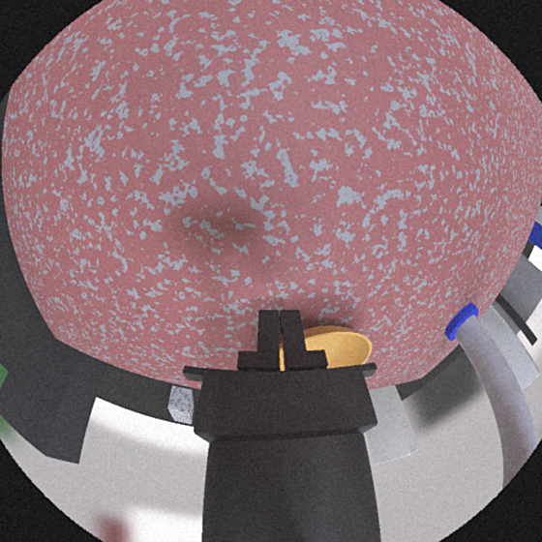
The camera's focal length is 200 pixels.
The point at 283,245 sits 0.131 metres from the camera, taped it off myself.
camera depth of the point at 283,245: 0.131 metres.
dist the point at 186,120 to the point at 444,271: 0.265 metres.
